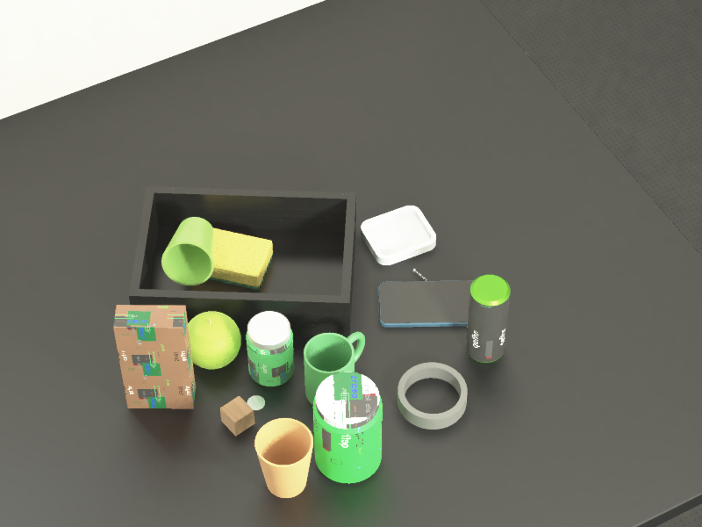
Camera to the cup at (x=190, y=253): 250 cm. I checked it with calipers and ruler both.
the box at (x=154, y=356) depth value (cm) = 229
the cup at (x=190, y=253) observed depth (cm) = 250
